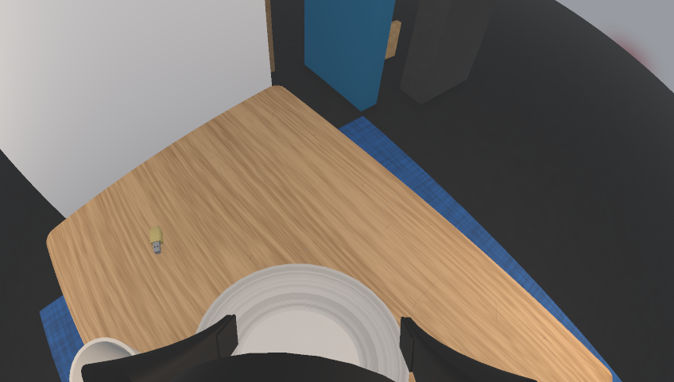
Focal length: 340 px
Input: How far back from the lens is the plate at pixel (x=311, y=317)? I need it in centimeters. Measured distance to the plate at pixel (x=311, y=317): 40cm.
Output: 40cm
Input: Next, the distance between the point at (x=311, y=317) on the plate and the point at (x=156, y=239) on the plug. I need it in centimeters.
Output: approx. 24.4cm
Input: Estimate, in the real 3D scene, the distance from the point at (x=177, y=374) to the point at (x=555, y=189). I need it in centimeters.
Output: approx. 228.2cm
